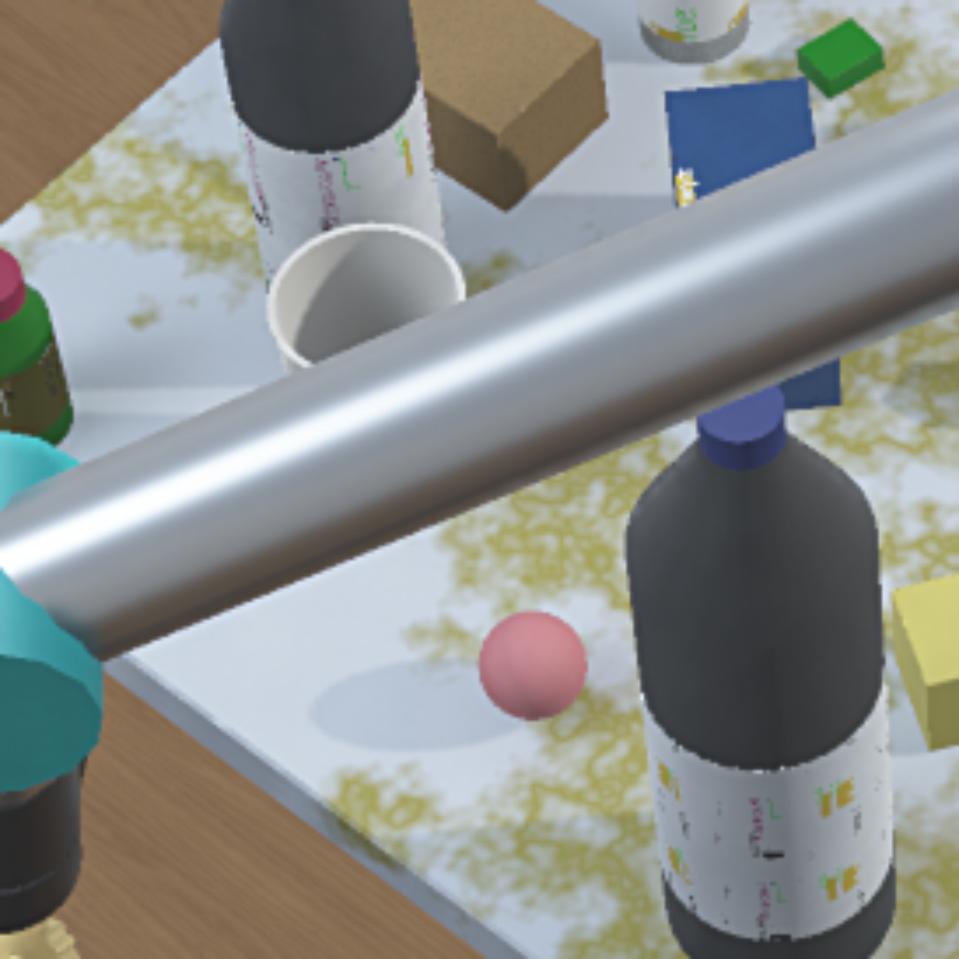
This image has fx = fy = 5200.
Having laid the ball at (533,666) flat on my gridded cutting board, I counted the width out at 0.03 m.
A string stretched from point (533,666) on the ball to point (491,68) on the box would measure 0.22 m.
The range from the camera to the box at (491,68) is 1.61 m.
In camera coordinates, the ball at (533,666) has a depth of 1.48 m.
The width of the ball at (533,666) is 0.03 m.
